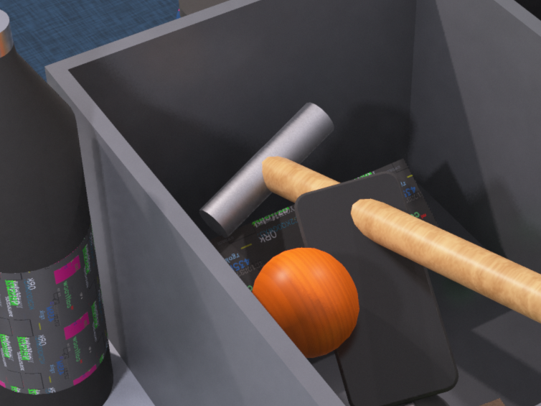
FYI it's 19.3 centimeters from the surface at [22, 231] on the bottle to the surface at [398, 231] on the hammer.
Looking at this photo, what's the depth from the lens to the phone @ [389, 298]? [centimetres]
75.3 centimeters
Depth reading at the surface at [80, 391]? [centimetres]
81.3 centimeters
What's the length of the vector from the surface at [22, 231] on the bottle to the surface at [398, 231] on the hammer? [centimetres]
19.3 centimeters
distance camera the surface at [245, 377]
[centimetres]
67 centimeters
